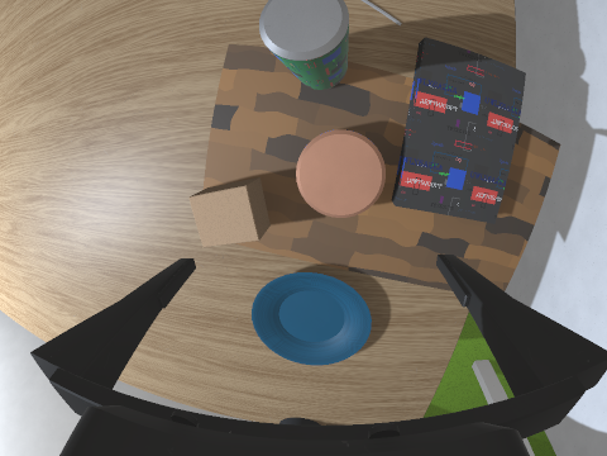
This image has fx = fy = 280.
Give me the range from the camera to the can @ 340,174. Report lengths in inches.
10

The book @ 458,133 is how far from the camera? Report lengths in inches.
9.2

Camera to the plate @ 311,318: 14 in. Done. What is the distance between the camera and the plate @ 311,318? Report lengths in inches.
14

